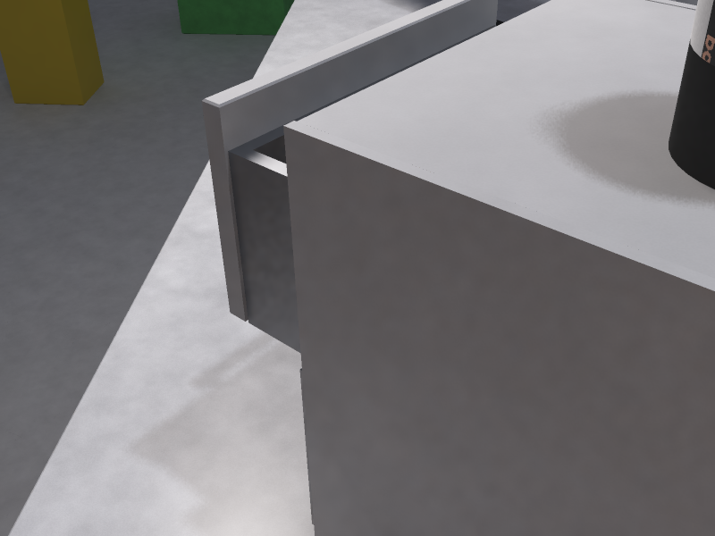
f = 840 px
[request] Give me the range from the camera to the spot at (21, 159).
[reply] Around 275.1 cm
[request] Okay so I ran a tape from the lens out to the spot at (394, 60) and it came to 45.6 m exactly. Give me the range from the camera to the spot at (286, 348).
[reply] Around 63.8 cm
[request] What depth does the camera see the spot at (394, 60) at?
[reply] 45.6 m can't be right. It looks like about 45.6 cm.
